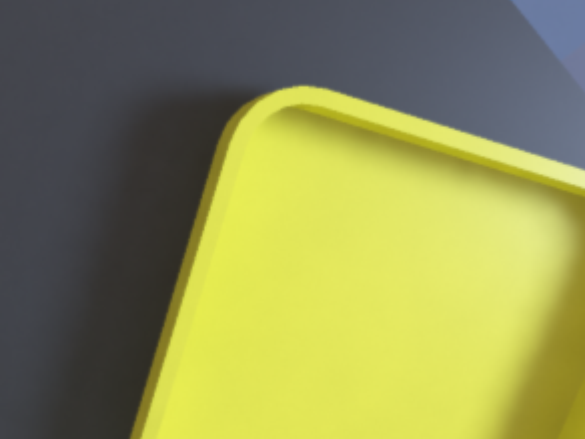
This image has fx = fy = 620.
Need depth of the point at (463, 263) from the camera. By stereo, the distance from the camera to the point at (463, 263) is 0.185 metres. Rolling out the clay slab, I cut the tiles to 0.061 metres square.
That's 0.185 metres.
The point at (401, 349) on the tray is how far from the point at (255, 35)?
I get 0.096 metres.
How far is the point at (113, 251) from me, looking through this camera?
0.162 metres from the camera.
